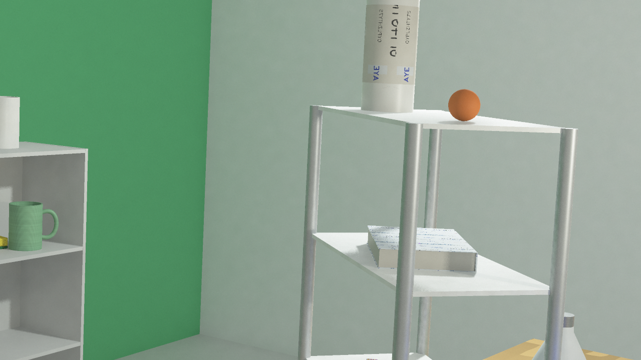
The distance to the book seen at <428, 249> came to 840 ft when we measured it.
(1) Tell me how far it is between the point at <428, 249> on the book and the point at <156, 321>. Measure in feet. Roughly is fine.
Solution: 12 ft
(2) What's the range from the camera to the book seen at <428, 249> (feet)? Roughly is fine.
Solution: About 4 ft, going by the photo. Is 840 ft a typo?
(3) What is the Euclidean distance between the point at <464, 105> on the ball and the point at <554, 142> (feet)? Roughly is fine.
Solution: 10 ft
